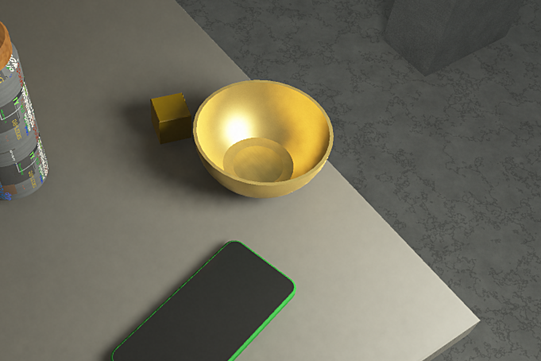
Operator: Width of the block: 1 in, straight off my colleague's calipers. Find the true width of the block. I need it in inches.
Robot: 1 in.
